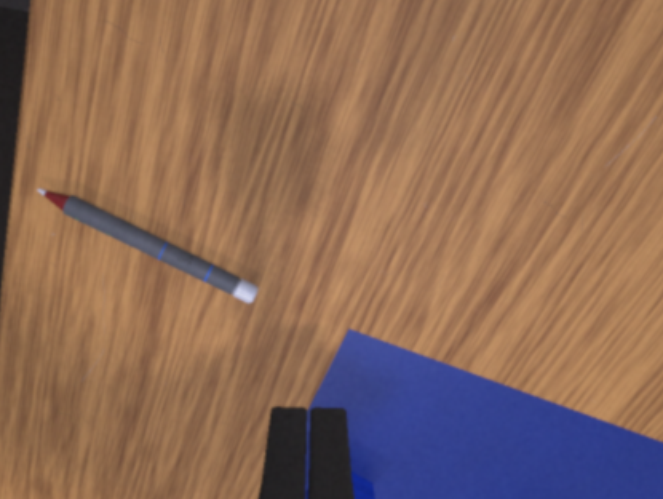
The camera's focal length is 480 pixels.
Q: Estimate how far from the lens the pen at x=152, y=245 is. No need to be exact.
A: About 19 centimetres
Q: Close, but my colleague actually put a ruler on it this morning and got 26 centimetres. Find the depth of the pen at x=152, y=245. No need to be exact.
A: 26 centimetres
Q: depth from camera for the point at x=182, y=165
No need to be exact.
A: About 26 centimetres
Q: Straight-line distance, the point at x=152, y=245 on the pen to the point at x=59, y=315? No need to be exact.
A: About 8 centimetres
